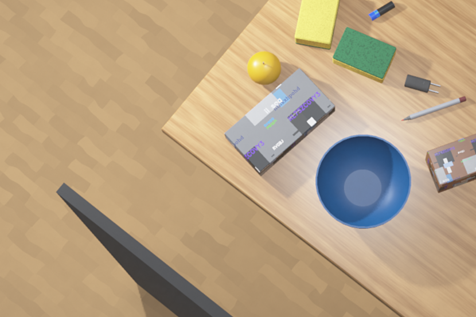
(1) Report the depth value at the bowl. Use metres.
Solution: 2.78 m.
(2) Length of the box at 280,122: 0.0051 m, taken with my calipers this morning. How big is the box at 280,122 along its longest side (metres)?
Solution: About 0.18 m, going by the photo. Is 0.0051 m a typo?
